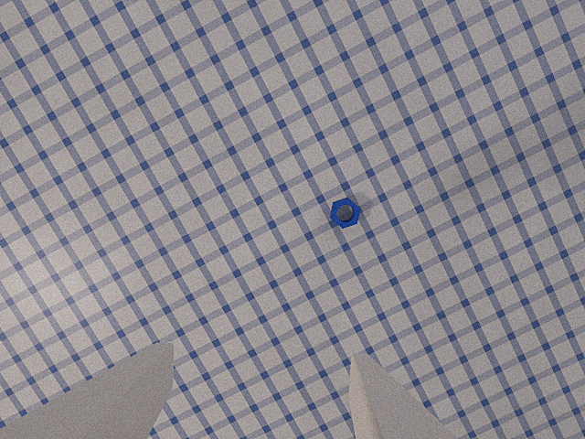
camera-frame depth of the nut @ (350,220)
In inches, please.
approx. 9.6 in

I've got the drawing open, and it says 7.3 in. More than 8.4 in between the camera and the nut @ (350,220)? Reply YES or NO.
NO

